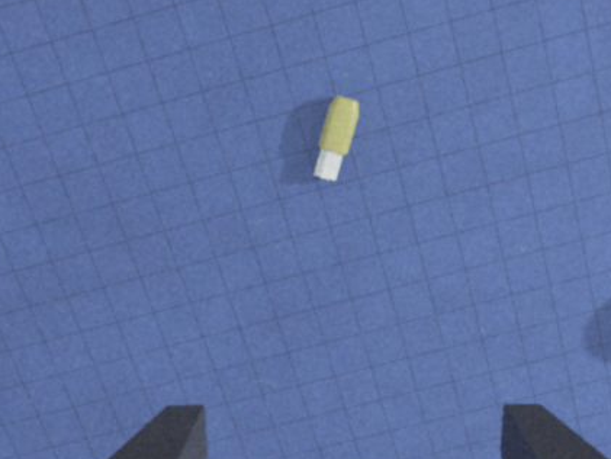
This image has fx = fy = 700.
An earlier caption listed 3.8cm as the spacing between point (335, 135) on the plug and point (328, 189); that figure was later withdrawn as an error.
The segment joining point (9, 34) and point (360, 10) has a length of 17.8cm.
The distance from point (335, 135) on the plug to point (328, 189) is 3.4cm.
